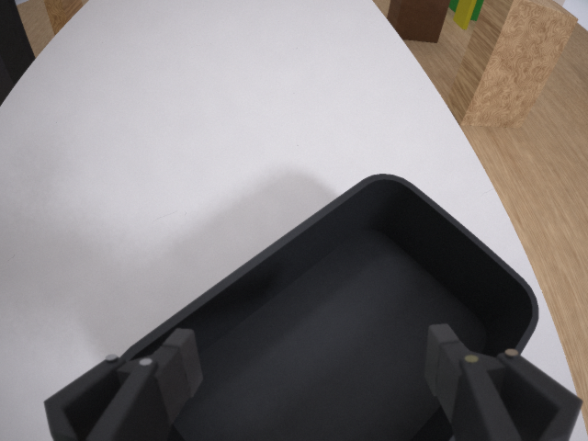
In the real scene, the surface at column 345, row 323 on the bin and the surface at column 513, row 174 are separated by 150 cm, point to point.
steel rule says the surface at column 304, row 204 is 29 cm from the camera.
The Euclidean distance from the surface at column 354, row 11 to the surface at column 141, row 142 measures 44.1 cm.
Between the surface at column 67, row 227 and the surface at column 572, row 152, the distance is 217.4 cm.
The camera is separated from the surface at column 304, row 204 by 29 cm.
